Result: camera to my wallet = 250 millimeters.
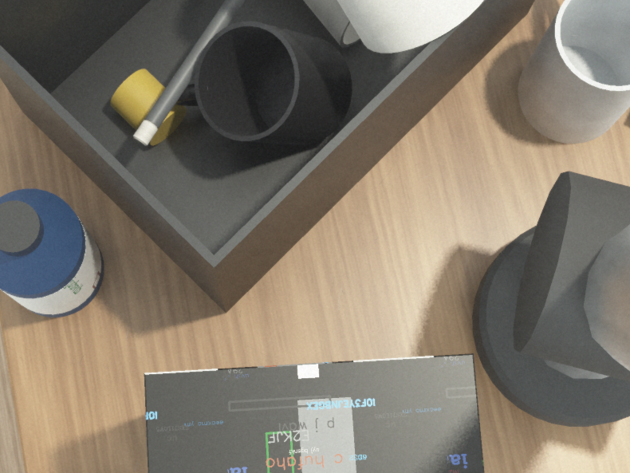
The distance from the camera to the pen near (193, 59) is 769 millimeters.
